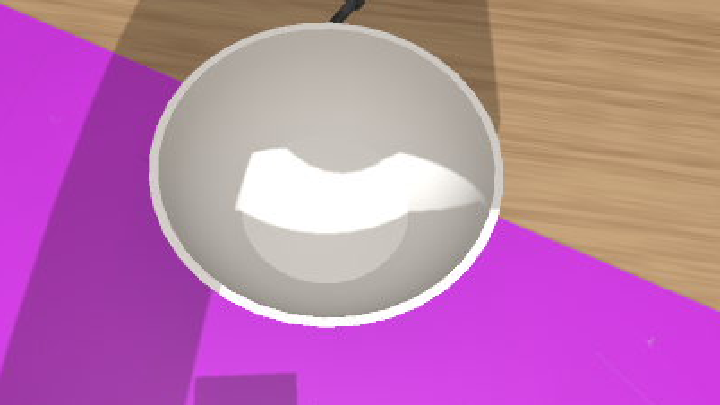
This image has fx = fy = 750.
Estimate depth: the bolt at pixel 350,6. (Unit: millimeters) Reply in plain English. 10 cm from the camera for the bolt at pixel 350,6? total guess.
I'd estimate 330mm.
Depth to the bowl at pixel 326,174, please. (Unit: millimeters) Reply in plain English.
Around 289mm.
